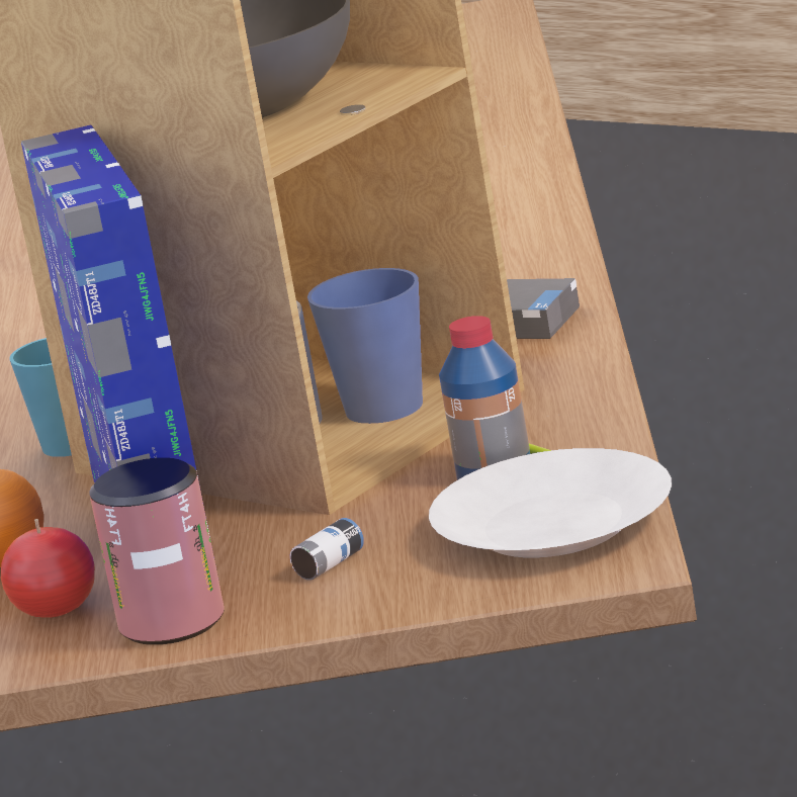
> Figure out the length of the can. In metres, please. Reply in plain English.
close to 0.13 m
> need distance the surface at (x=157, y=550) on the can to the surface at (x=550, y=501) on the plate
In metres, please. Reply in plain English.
Somewhere around 0.3 m.
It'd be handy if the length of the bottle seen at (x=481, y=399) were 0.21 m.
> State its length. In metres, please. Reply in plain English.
Around 0.11 m, longest side.
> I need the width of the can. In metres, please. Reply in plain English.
0.07 m, roughly.
